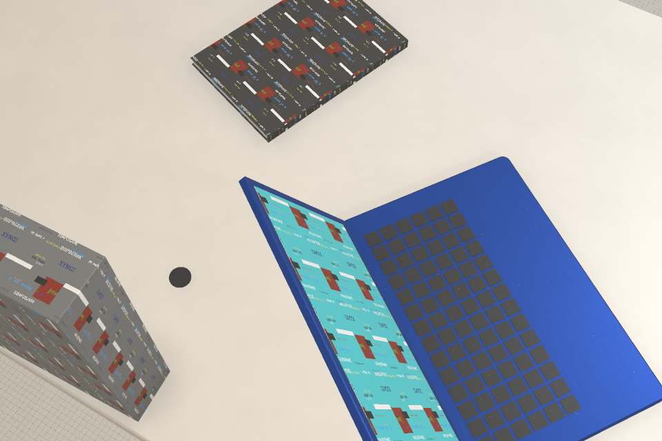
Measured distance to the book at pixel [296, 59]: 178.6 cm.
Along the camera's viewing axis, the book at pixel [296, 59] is 178.6 cm out.
